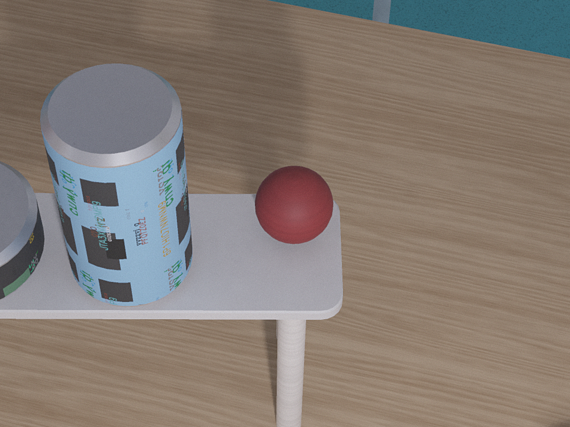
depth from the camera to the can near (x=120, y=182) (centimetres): 56
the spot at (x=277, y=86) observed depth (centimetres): 94
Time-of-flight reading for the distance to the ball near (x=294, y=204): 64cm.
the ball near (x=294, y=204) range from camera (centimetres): 64
